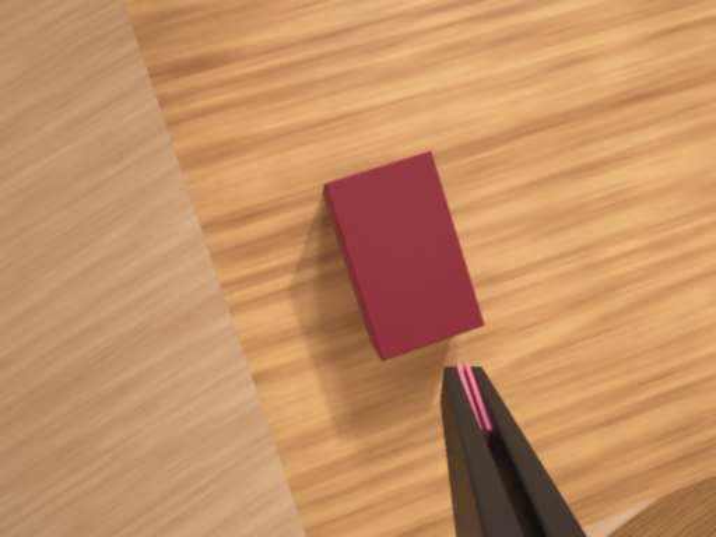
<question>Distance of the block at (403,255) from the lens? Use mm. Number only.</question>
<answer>202</answer>
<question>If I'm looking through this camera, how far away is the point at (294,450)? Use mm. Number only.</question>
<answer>238</answer>
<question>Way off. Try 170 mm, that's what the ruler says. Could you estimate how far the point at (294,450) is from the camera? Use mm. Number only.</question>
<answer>170</answer>
